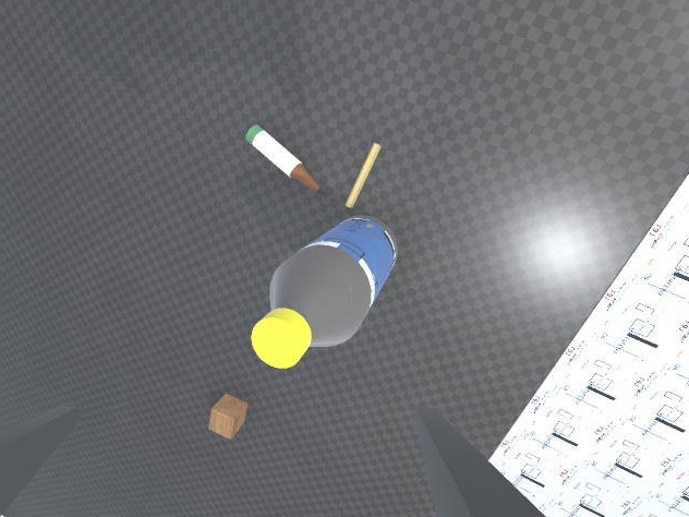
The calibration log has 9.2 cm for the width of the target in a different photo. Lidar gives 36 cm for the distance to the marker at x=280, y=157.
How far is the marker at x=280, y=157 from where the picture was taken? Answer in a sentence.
The scene depth at the marker at x=280, y=157 is 36 cm.
